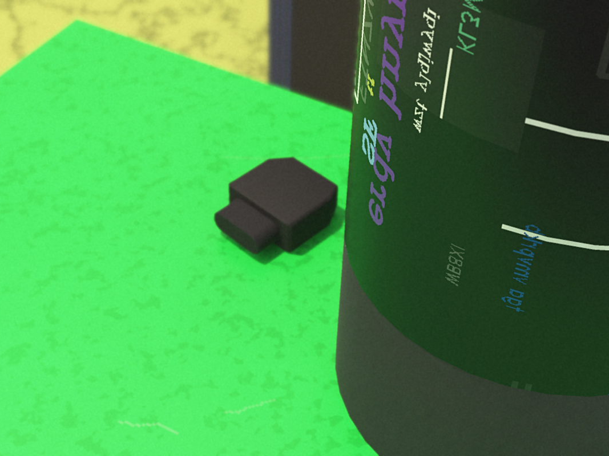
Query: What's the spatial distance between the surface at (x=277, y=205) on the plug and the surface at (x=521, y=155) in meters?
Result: 0.113m
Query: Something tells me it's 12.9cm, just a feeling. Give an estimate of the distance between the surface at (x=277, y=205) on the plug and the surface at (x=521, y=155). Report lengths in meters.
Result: 0.113m
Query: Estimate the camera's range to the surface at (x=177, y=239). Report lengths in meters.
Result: 0.249m
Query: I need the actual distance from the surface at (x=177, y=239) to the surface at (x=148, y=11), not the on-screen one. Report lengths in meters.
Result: 1.914m
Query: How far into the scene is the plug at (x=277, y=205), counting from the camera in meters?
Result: 0.244m
